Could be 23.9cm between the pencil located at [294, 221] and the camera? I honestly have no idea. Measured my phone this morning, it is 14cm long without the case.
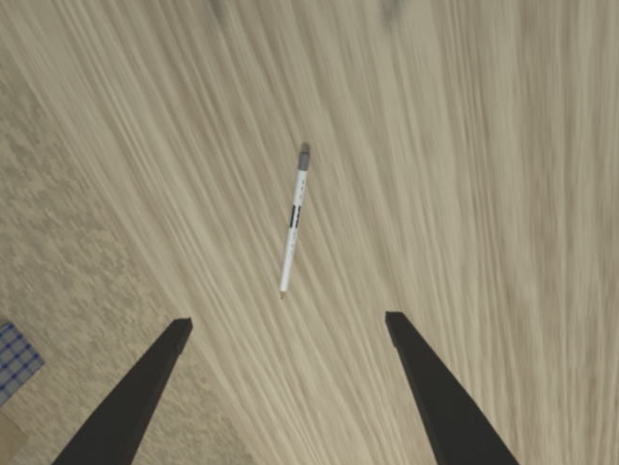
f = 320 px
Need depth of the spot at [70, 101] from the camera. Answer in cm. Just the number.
25.5
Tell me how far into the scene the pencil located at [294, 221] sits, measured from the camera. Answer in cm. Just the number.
28.5
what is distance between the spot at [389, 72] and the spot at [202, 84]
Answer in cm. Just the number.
14.5
